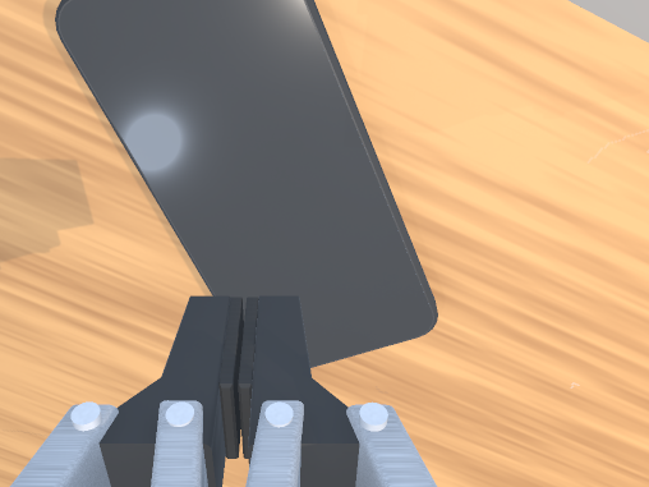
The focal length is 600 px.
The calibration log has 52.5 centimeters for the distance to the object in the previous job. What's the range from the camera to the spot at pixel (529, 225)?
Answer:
Approximately 20.4 centimeters.
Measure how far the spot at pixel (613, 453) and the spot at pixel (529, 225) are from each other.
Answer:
Approximately 11.5 centimeters.
